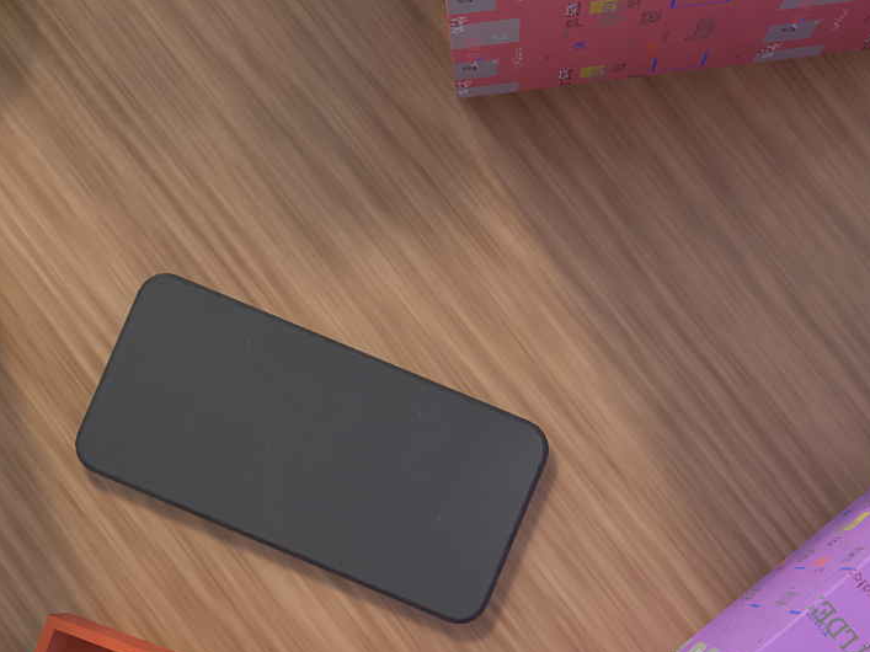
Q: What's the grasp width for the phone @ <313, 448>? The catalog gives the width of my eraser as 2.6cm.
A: 7.2cm
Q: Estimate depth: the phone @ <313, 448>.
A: 86.9cm
